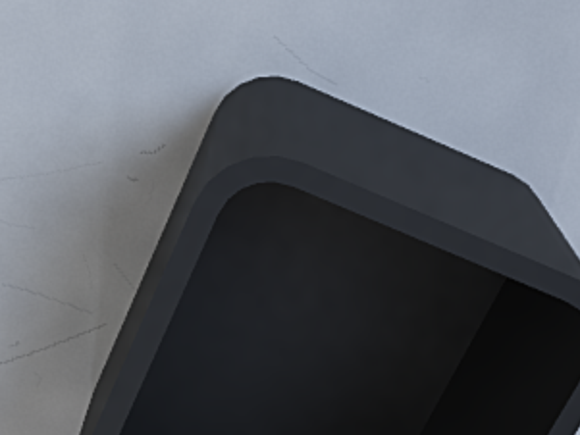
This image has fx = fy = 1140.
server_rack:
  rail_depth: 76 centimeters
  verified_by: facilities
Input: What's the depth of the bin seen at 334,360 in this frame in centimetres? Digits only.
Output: 27.3
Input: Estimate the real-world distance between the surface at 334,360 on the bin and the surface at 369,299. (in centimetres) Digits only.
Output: 1.8
